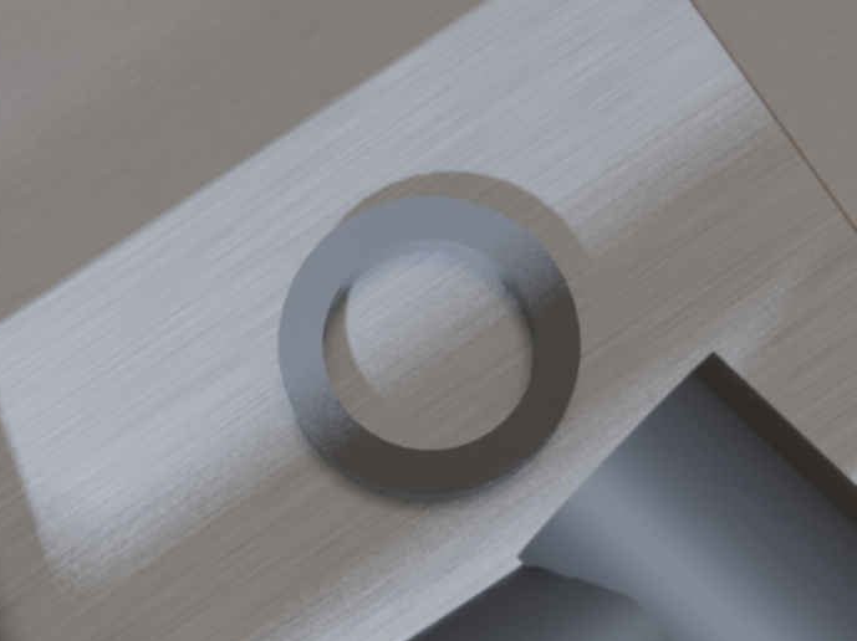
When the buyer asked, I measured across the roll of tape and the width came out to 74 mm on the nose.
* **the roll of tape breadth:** 74 mm
